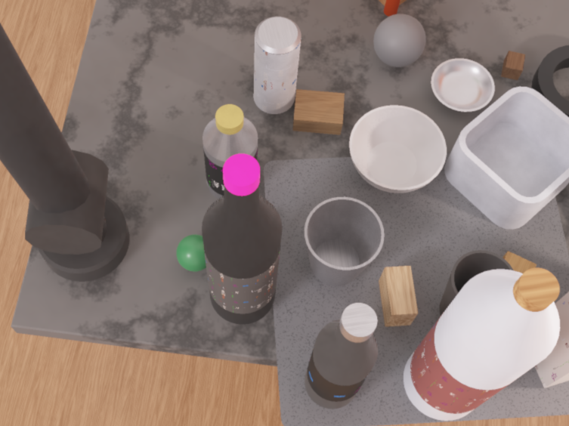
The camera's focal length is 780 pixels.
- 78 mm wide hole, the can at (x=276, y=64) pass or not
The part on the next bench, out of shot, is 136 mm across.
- Yes.
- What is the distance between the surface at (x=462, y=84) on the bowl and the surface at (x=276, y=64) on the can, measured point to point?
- Approximately 274 mm.
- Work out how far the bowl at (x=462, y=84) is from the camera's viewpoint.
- Approximately 1022 mm.
